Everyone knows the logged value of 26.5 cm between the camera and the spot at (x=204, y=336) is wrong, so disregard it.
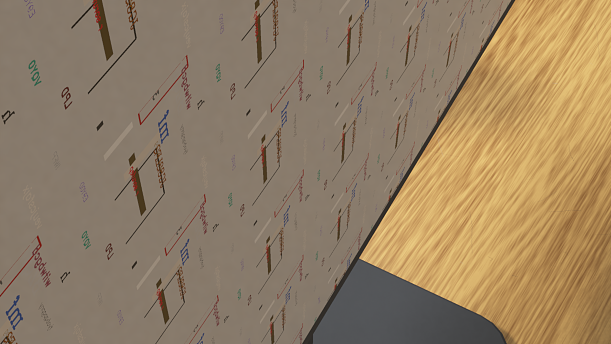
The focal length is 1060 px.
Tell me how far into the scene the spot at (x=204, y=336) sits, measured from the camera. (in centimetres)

34.3

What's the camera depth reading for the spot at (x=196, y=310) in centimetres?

32.6

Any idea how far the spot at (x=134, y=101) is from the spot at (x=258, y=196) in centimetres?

10.9

